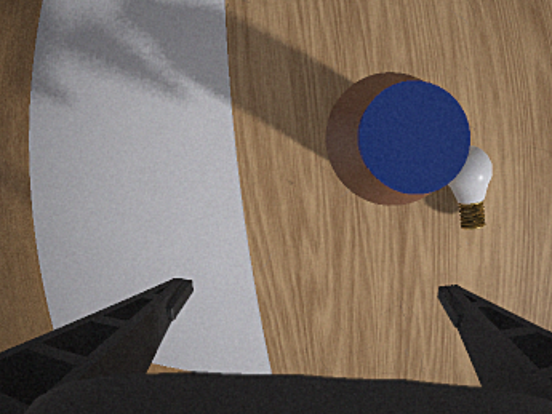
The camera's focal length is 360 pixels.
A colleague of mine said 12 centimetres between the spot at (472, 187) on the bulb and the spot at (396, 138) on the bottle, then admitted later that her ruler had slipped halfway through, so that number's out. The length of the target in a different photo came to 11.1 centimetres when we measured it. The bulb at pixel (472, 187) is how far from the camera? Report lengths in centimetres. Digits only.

18.2

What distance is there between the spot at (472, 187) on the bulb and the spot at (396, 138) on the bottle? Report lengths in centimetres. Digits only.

12.7

